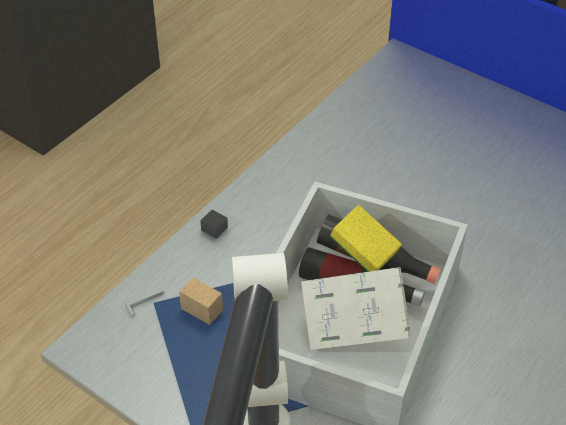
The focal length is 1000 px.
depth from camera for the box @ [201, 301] Around 1.8 meters.
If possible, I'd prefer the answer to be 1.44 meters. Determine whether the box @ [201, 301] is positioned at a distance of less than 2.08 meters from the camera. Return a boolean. True
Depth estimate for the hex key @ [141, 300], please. About 1.86 meters.
